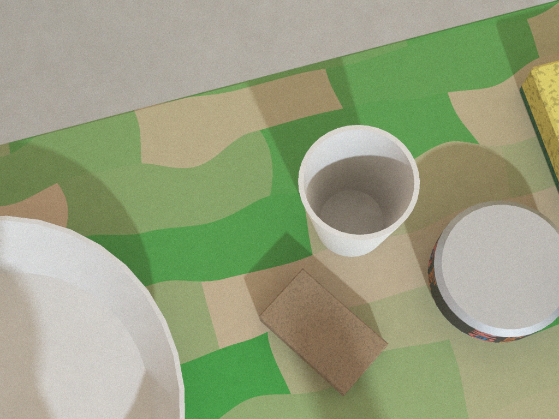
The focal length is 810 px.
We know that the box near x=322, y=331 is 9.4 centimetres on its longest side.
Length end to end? 9.4 centimetres.
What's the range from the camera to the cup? Approx. 71 centimetres.
